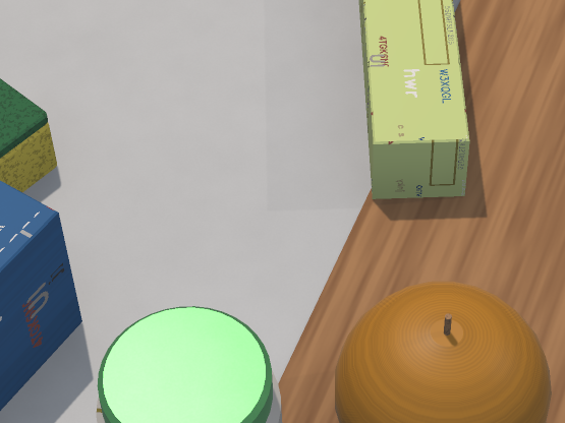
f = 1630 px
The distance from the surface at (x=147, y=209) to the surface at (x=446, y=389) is 200 mm.
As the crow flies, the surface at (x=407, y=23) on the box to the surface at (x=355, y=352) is 197 mm.
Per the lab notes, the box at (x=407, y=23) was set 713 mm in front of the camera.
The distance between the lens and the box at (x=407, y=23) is 713 mm.
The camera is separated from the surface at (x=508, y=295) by 666 mm.
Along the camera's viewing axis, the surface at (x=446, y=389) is 558 mm out.
